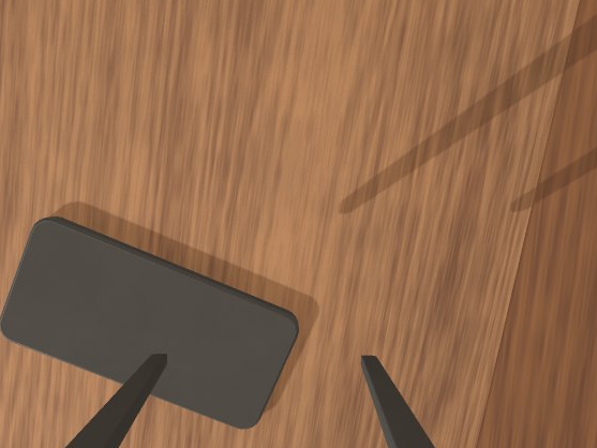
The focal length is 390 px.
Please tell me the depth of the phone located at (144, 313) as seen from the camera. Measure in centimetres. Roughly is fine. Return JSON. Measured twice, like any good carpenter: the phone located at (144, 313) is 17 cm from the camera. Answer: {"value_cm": 17}
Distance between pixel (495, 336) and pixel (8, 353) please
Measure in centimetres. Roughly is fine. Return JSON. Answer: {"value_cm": 22}
